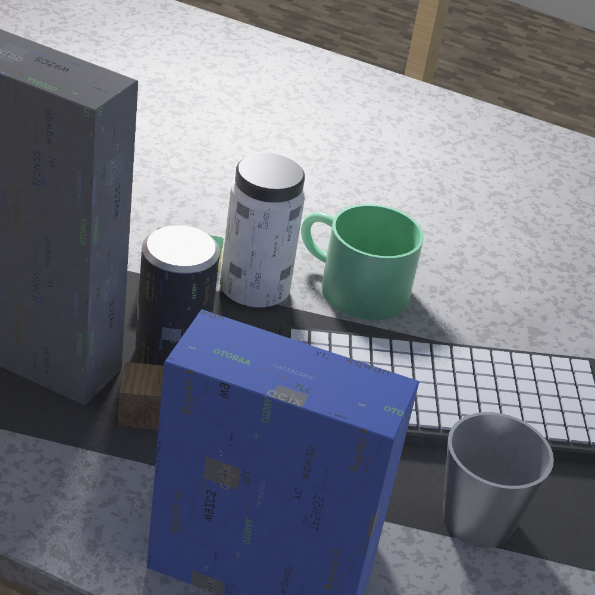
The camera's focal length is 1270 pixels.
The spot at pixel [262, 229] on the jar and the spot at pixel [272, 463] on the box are 353 millimetres apart.
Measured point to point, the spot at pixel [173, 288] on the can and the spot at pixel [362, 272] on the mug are 212 millimetres apart.
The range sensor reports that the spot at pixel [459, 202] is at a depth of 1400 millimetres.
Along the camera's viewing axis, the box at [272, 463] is 840 millimetres out.
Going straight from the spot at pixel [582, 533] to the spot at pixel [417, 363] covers 214 millimetres.
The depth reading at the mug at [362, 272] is 1183 millimetres.
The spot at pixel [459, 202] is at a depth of 1400 millimetres.
